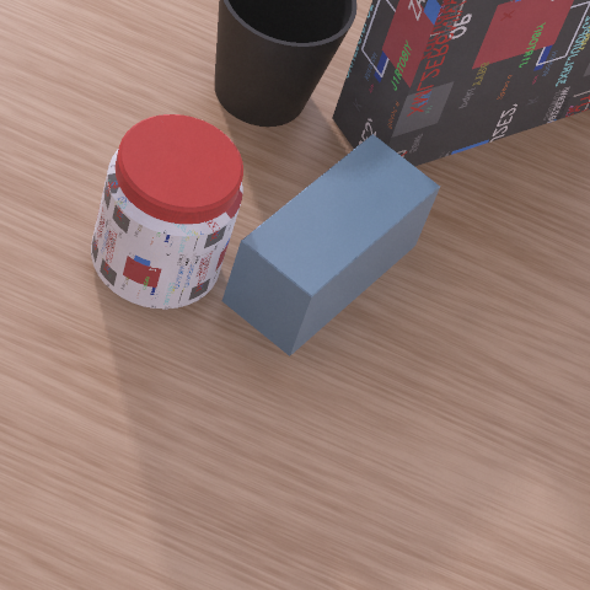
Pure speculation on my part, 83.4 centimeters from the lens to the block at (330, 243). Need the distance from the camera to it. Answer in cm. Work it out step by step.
Physical span ≈ 13.9 cm
Edges: (243, 317), (414, 167)
Span in the image = √((414 − 243)² + (317 − 167)²) = 227 px
Focal length ≈ 2130 px
Depth = focal length × physical span / span in the image = 2130 × 13.9 / 227 = 130.4 cm
